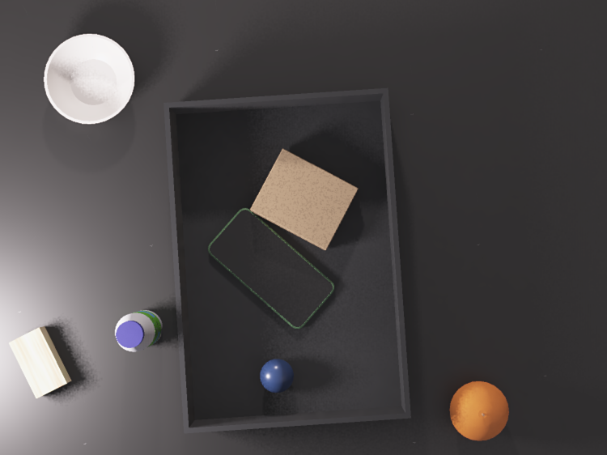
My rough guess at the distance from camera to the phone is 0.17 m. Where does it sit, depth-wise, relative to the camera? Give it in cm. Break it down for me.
Physical span ≈ 7.2 cm
Edge pixels: (251, 291), (290, 246)
Span in the image = √((290 - 251)² + (291 - 246)²) = 60 px
Focal length ≈ 1300 px
Distance = focal length · physical span / span in the image = 1300 · 7.2 / 60 = 156.0 cm
